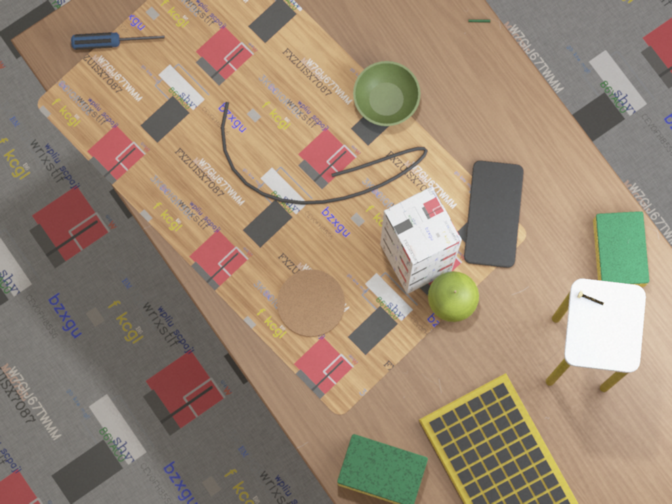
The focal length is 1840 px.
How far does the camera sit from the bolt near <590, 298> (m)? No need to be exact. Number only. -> 2.2
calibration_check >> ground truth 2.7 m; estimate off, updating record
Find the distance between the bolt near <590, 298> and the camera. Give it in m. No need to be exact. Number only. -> 2.7
